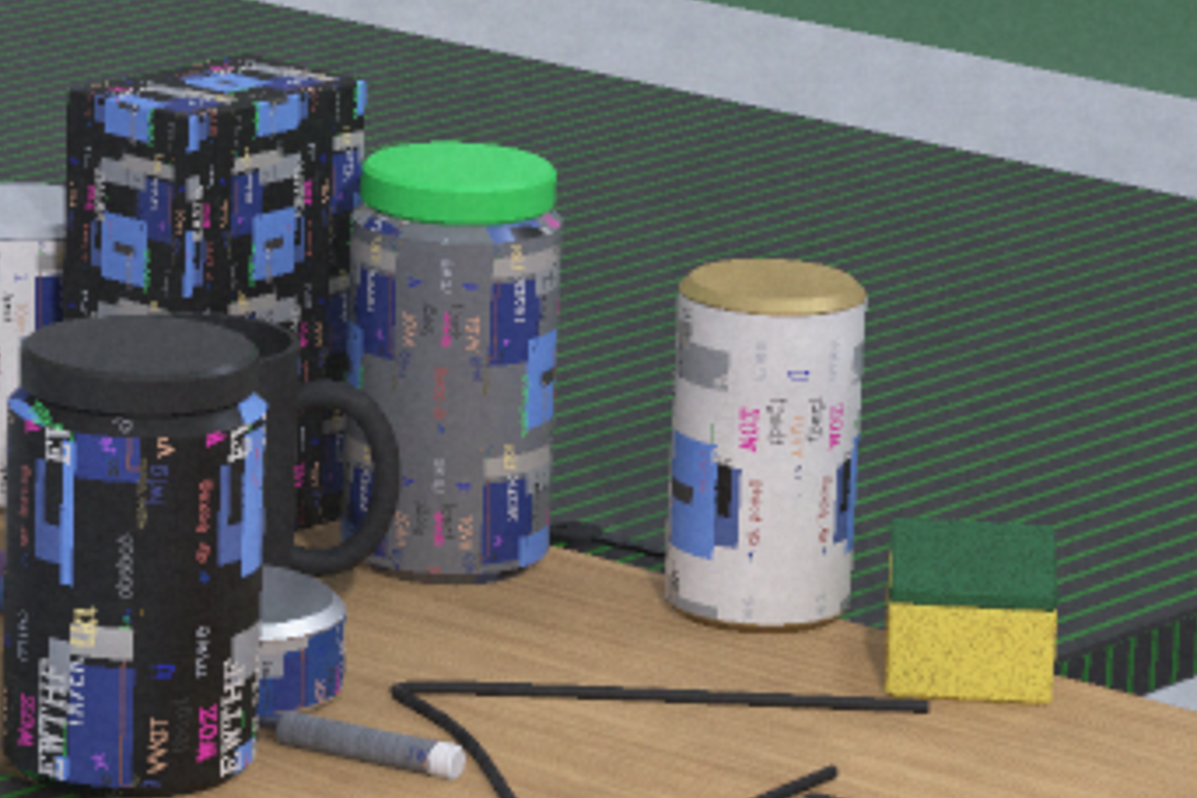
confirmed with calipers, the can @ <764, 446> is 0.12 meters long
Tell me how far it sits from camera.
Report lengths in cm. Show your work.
True span ≈ 12.0 cm, as given
Edges: (754, 632), (774, 262)
Span in pixels = √((774 − 754)² + (632 − 262)²) = 371 px
Focal length ≈ 7350 px
Distance = focal length × true span ÷ span in pixels = 7350 × 12.0 ÷ 371 = 237.7 cm
